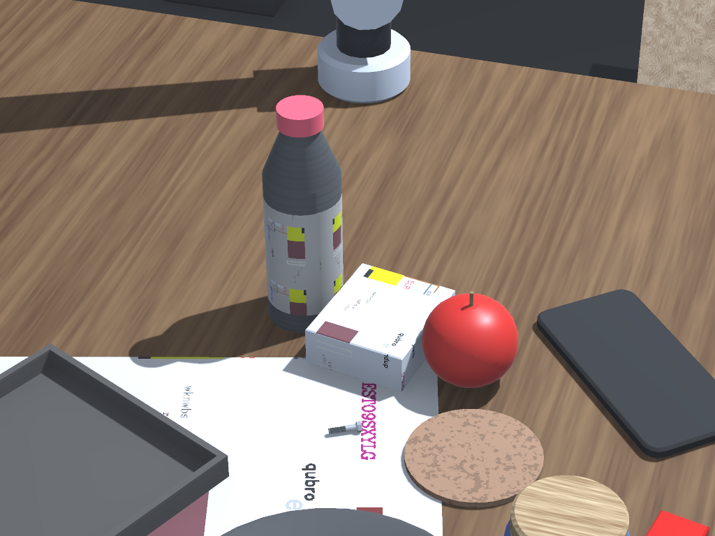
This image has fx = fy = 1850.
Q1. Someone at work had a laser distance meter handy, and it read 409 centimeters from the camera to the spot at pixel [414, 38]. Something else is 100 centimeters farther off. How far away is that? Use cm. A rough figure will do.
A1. 509 centimeters

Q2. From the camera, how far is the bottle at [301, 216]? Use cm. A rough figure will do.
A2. ~141 centimeters

